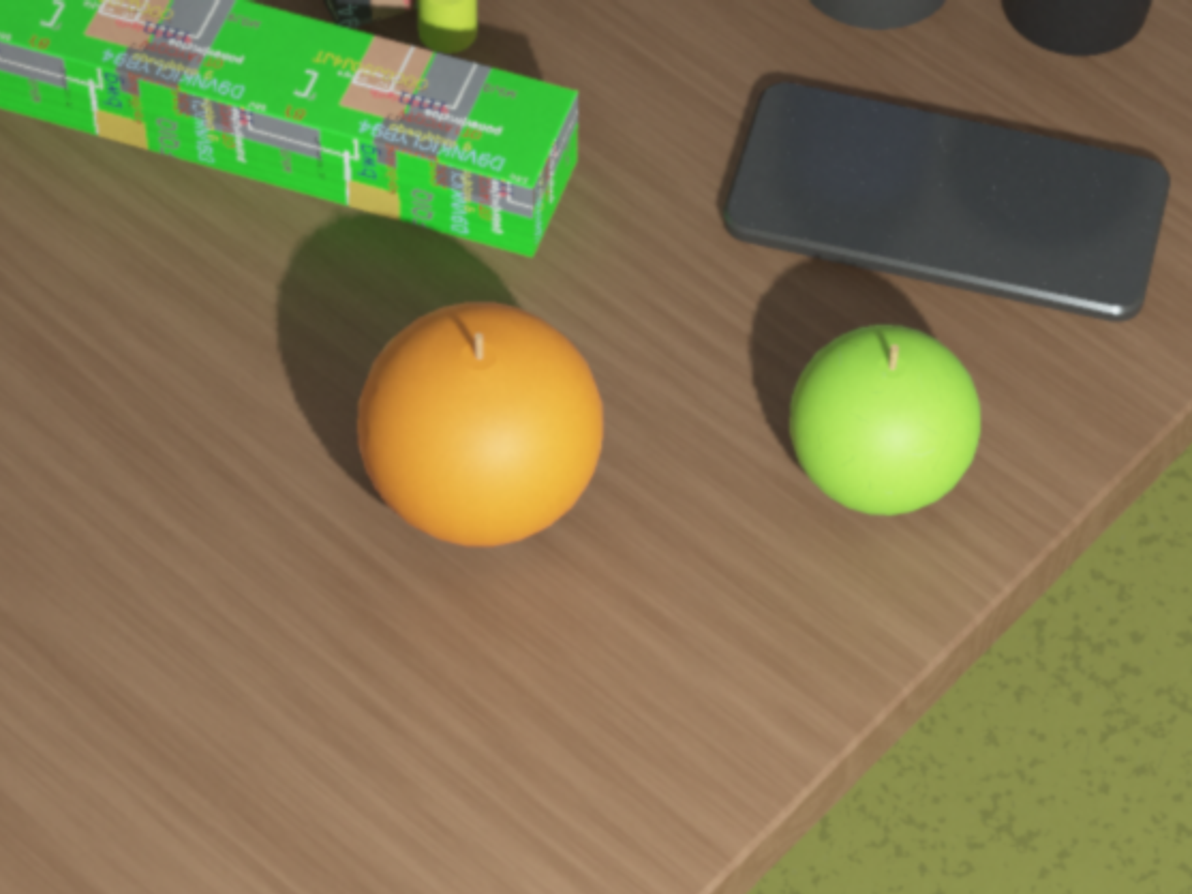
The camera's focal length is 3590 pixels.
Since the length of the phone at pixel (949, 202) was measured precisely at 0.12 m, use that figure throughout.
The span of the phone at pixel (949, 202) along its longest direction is 0.12 m.
